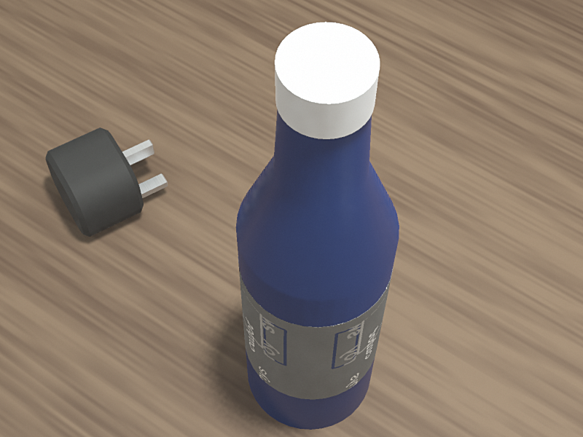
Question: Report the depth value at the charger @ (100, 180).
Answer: Somewhere near 49 centimetres.

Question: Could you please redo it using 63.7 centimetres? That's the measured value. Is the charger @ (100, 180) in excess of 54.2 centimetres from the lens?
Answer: yes

